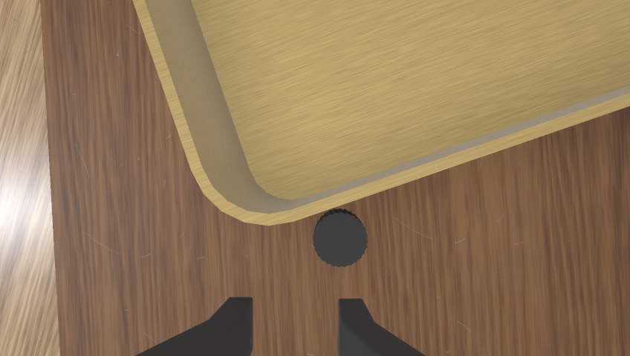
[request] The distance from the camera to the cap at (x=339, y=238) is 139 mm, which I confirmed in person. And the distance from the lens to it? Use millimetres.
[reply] 139
